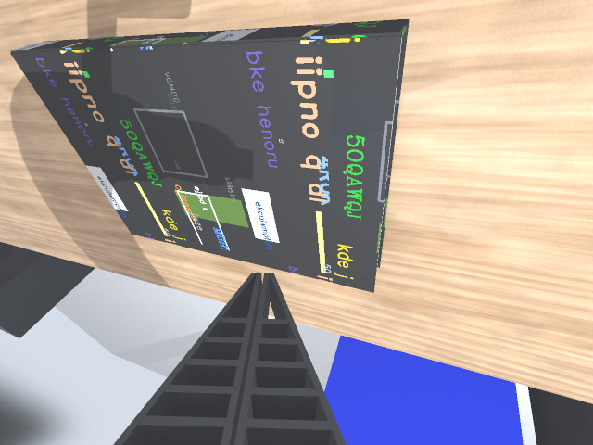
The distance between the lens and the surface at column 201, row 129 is 174 millimeters.
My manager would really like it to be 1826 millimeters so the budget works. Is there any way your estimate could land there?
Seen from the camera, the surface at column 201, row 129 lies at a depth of 174 millimeters.
